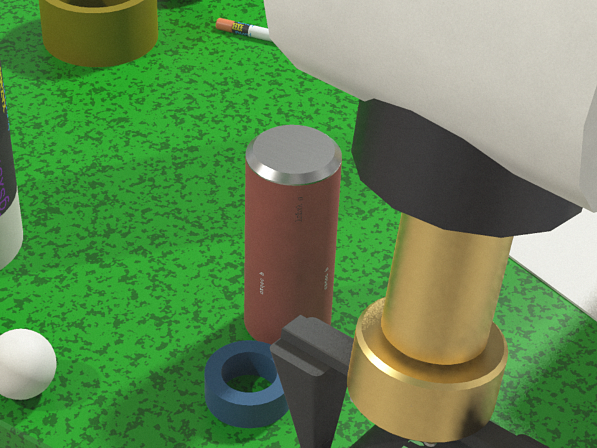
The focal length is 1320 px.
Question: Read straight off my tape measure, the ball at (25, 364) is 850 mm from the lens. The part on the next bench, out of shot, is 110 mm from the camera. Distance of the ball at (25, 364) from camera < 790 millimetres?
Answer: No

